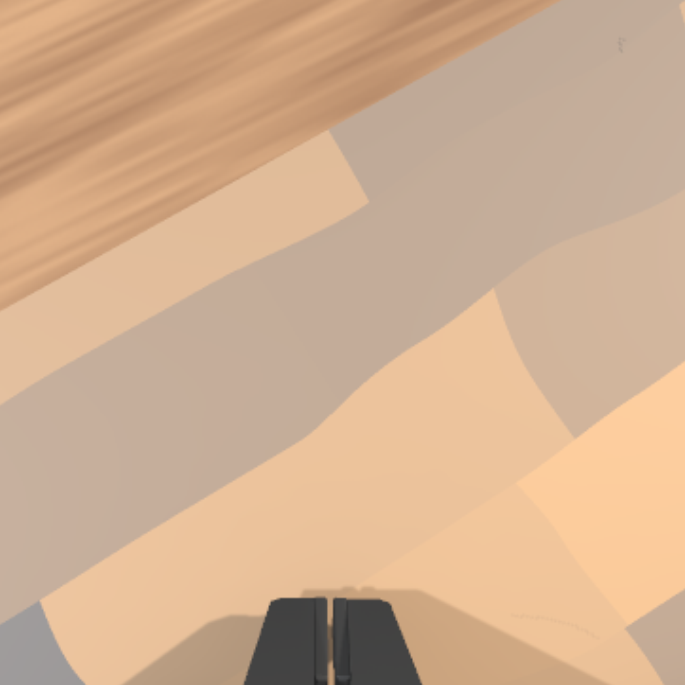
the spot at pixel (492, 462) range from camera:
14 centimeters
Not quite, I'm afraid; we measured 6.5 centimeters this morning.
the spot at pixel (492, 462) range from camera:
6.5 centimeters
